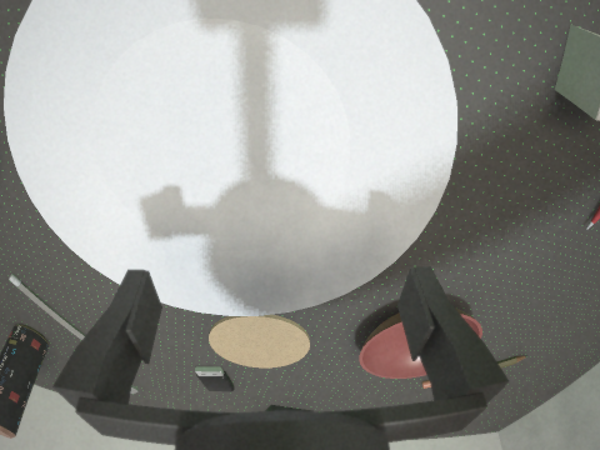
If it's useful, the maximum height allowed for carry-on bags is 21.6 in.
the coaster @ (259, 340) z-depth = 12.9 in
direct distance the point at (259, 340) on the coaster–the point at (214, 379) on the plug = 3.9 in
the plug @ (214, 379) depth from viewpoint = 14.7 in
